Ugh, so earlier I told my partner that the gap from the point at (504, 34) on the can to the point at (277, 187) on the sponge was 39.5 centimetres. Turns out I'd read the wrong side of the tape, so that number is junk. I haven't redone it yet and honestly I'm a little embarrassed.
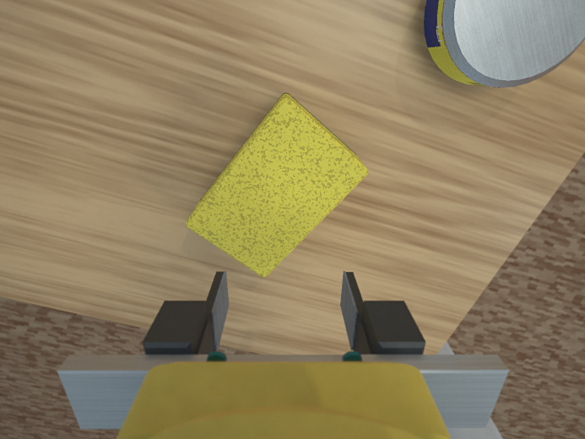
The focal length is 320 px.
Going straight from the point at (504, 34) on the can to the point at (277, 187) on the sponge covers 14.9 centimetres.
